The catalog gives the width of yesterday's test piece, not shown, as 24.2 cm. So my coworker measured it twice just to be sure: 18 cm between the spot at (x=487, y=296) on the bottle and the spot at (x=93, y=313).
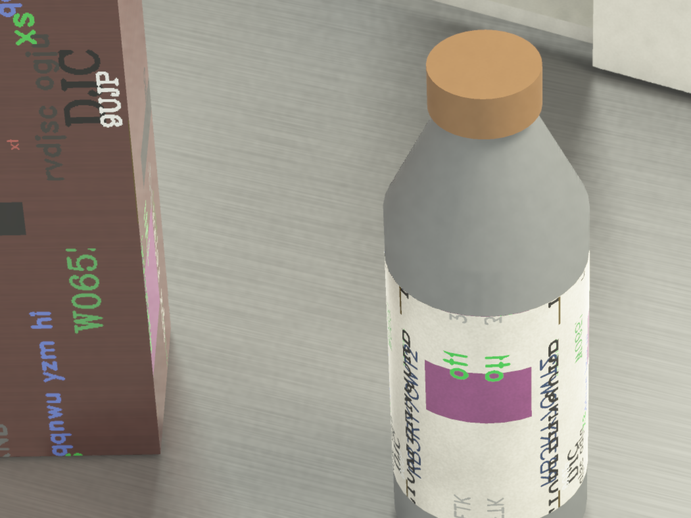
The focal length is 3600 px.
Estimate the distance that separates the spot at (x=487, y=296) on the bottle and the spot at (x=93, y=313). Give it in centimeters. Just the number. 18
